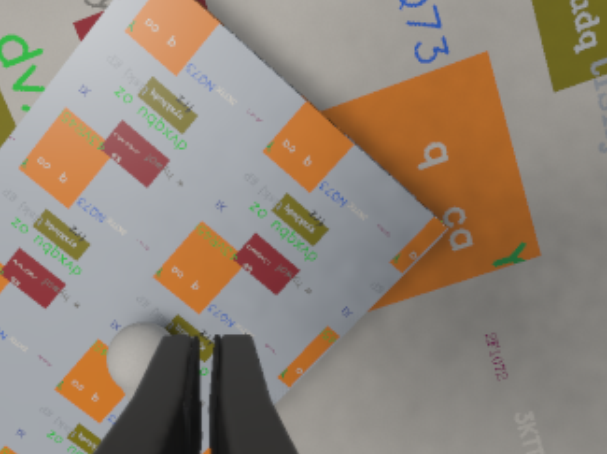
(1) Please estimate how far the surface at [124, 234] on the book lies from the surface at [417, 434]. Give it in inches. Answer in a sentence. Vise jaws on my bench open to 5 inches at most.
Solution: Taking depth into account, the surface at [124, 234] on the book and the surface at [417, 434] are 5.4 inches apart.
